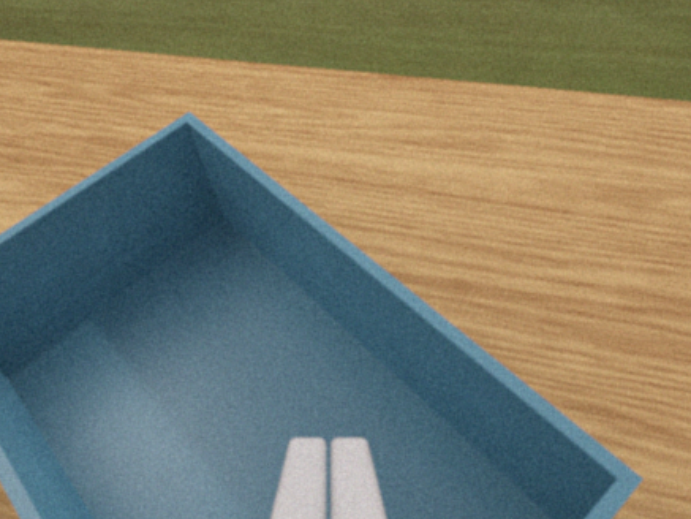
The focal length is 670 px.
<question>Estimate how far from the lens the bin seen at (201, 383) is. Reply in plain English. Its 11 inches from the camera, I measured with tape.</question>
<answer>The bin seen at (201, 383) sits 11 inches from the camera.</answer>
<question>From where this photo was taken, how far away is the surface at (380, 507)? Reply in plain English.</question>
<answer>Seen from the camera, the surface at (380, 507) lies at a depth of 4.4 inches.</answer>
